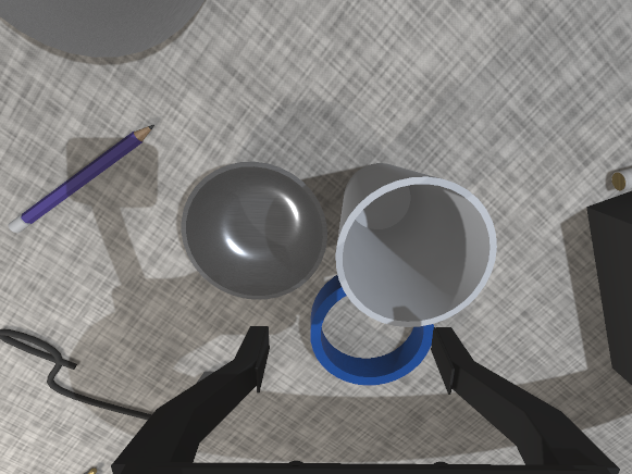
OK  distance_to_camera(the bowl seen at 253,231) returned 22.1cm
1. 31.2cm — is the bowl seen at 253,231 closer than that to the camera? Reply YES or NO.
YES
